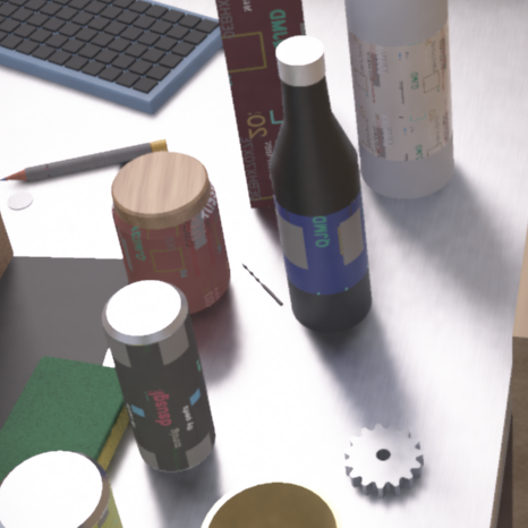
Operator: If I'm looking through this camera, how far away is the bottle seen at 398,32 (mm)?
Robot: 1020 mm
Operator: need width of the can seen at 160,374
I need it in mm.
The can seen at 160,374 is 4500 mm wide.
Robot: That 4500 mm doesn't fit this picture. I'd estimate 51 mm.
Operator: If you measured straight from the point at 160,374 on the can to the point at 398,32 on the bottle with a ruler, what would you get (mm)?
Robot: 306 mm
